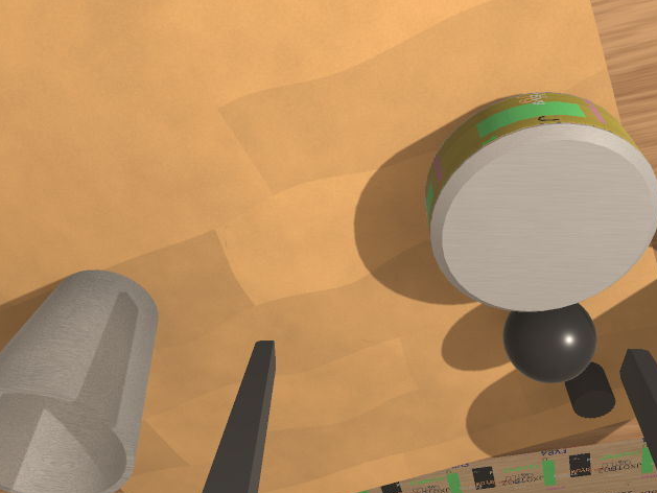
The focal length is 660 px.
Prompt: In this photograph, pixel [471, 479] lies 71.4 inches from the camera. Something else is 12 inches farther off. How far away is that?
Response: 83.4 inches

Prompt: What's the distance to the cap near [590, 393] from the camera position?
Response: 12.9 inches

